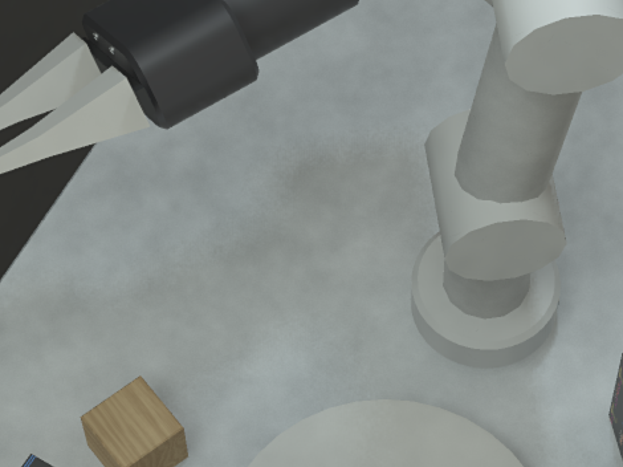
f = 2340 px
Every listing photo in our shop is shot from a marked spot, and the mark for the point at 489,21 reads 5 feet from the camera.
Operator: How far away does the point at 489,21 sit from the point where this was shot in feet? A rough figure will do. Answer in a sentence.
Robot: The depth is 5 feet.
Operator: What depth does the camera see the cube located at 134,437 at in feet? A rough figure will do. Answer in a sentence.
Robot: The camera is 4 feet from the cube located at 134,437.
